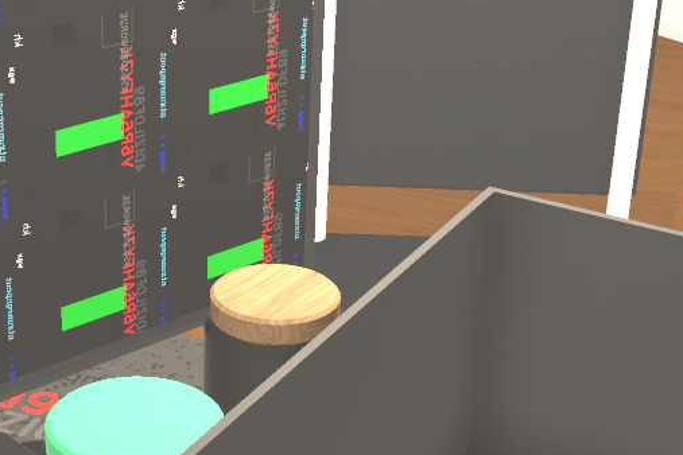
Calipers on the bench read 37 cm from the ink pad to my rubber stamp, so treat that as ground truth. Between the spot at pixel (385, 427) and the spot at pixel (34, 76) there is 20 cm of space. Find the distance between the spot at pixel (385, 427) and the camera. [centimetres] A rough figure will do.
70 cm
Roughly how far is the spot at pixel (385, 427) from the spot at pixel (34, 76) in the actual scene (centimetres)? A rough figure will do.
20 cm
